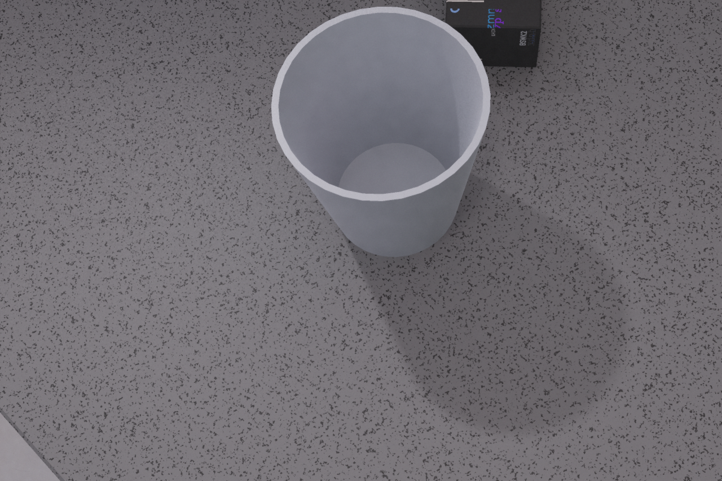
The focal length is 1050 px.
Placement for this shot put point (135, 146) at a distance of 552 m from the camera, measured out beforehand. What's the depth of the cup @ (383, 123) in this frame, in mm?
519 mm.
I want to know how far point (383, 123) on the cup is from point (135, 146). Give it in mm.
135 mm.
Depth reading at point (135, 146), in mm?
I think there's been a mix-up: it looks like 552 mm, not 552 m.
